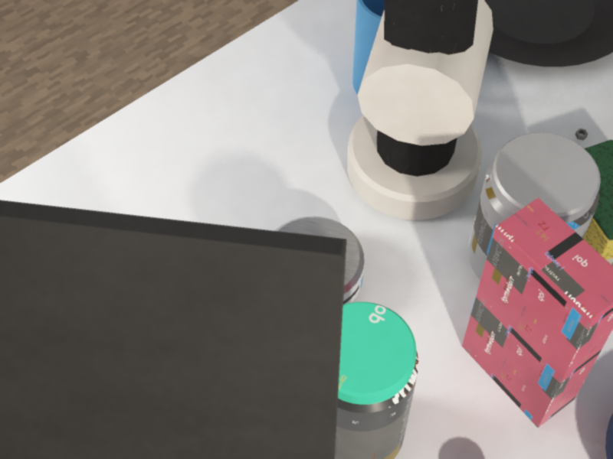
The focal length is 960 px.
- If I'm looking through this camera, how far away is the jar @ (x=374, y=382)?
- I'd estimate 61.2 cm.
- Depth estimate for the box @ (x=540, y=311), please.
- Depth: 64.8 cm.
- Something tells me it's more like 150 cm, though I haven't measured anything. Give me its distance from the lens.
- Roughly 64.8 cm from the viewpoint.
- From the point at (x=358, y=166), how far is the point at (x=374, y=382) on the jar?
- My estimate is 27.9 cm.
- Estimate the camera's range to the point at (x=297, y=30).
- The camera is 98.7 cm from the point at (x=297, y=30).
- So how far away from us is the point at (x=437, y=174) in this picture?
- Somewhere near 83.9 cm.
